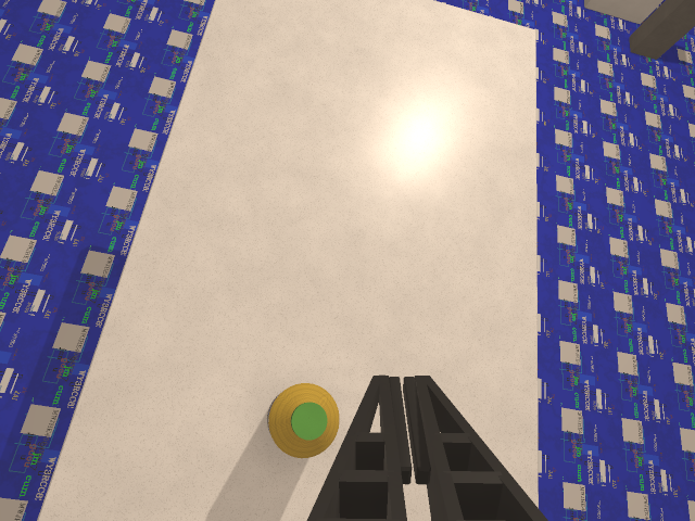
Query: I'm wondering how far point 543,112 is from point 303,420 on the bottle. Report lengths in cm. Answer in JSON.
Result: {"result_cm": 163.6}
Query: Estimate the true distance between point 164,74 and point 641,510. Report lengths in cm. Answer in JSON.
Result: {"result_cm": 191.3}
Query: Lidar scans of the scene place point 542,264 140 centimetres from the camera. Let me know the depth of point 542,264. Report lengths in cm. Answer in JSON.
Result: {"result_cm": 140}
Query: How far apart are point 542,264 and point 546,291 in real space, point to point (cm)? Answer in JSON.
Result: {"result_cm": 8.9}
